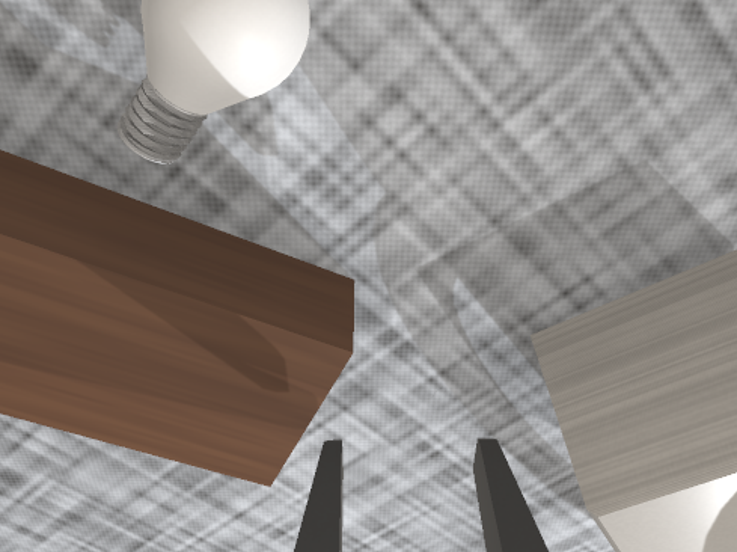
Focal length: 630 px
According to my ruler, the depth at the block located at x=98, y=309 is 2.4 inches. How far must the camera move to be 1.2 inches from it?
1.2 inches.
